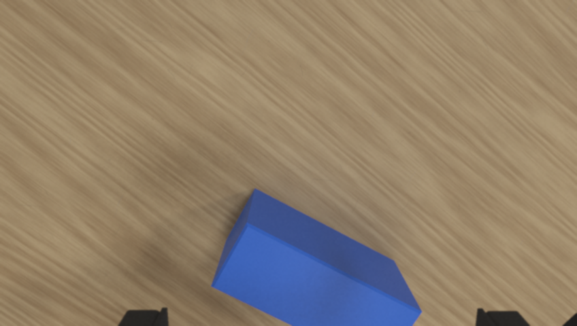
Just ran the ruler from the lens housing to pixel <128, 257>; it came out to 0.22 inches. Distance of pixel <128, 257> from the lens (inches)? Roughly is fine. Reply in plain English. About 13 inches, going by the photo. Is 0.22 inches a typo?
